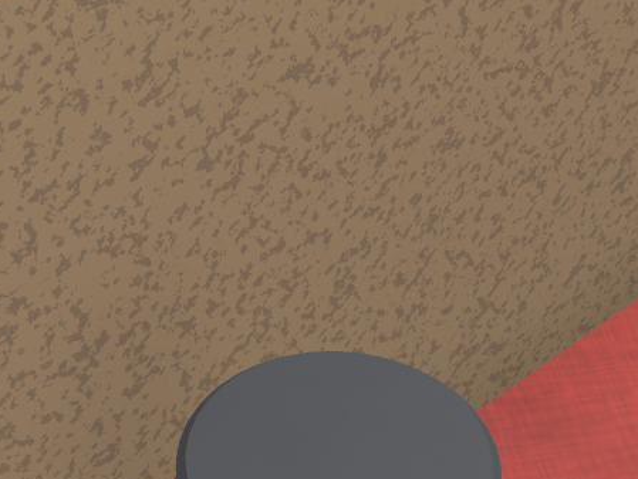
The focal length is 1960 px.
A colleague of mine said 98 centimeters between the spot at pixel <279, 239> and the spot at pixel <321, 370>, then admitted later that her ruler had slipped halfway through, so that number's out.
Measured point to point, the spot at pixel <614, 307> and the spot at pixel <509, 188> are 10 centimeters apart.
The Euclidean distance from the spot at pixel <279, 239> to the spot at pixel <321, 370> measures 6 centimeters.
